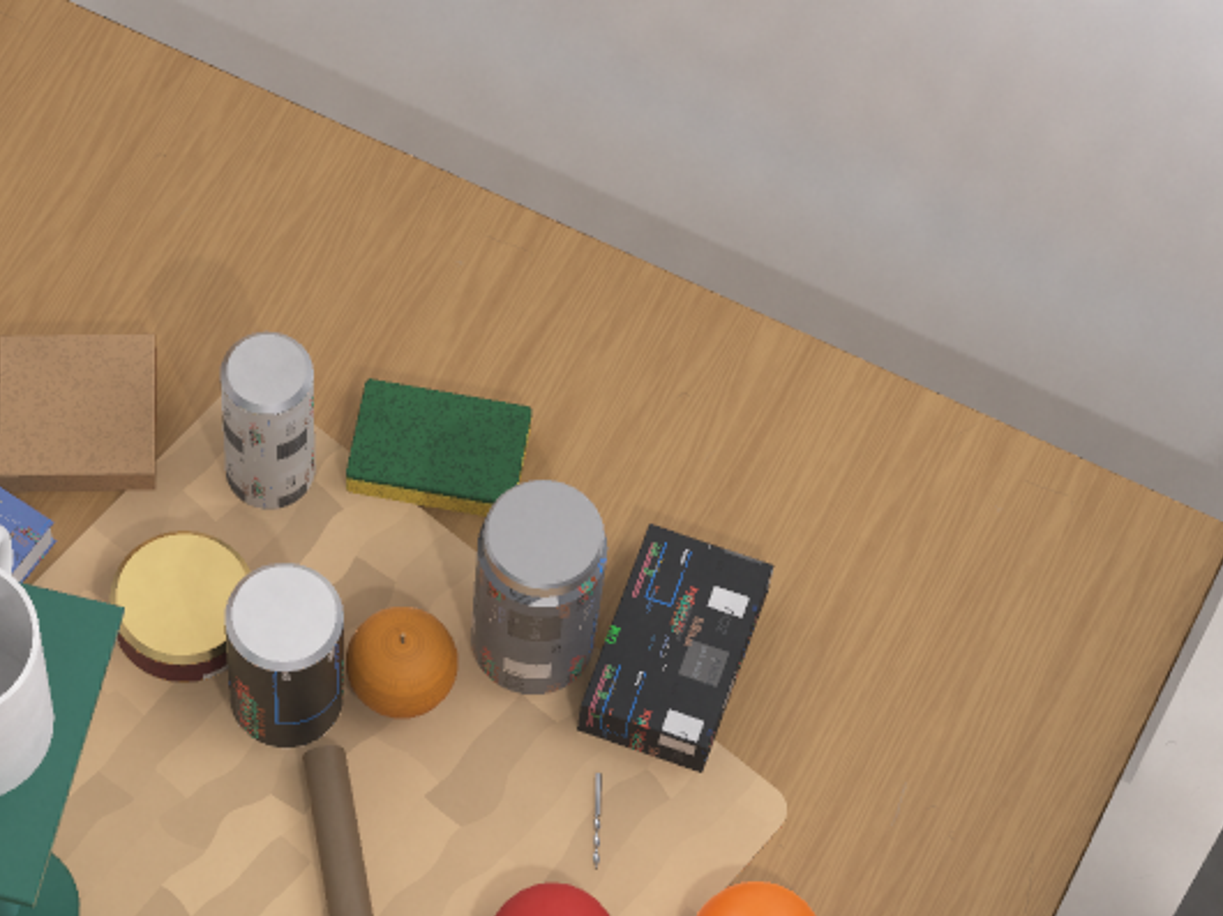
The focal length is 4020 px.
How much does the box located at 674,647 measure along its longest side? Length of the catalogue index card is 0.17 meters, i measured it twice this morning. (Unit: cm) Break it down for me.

Distance from the camera ≈ 231.6 cm
Endpoints: (636, 751), (711, 545)
Apparent size = √((711 − 636)² + (751 − 545)²) = 219 px
Physical size = distance from the camera × apparent size ÷ focal length = 231.6 × 219 ÷ 4020 = 12.6 cm
